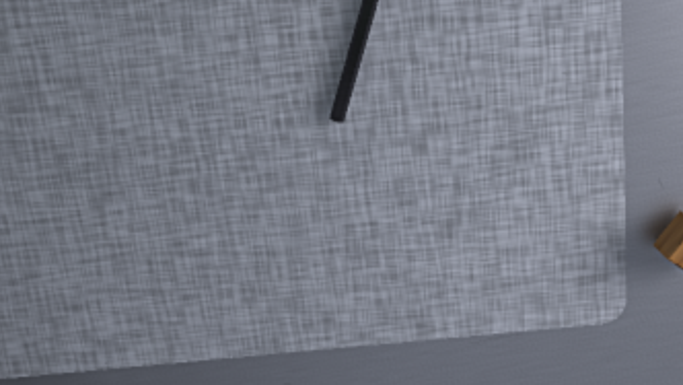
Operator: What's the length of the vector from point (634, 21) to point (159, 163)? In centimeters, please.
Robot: 23
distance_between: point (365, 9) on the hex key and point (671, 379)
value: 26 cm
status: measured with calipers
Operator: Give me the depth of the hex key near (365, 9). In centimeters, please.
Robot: 38.5
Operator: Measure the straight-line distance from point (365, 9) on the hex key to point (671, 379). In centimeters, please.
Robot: 26
